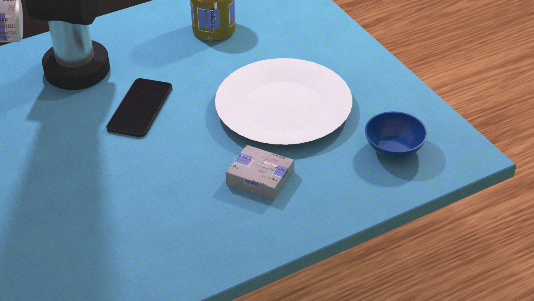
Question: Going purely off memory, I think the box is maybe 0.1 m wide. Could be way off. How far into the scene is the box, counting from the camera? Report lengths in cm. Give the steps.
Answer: True size ≈ 9.5 cm
Opposite edges: (232, 162), (287, 180)
Apparent size = √((287 − 232)² + (180 − 162)²) = 58 px
Focal length ≈ 910 px
Distance = focal length × true size ÷ apparent size = 910 × 9.5 ÷ 58 = 149.1 cm
